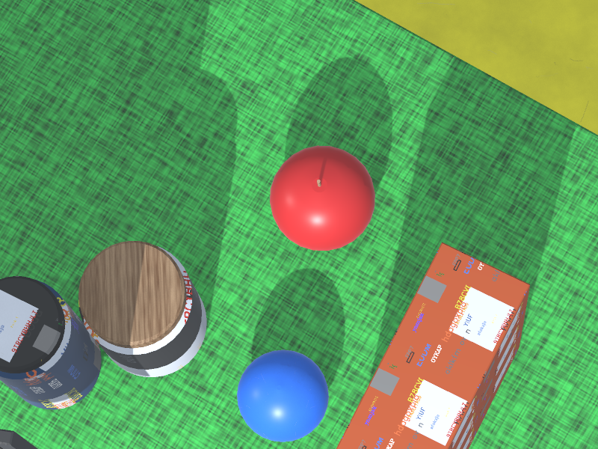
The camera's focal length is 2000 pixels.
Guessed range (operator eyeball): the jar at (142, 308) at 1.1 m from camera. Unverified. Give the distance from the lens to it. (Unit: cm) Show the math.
True span ≈ 8.0 cm
Edges: (97, 342), (187, 274)
Apparent span = sqrt((187 - 97)^2 + (342 - 274)^2) = 113 px
Distance = focal length * true span / apparent span = 2000 * 8.0 / 113 = 141.6 cm
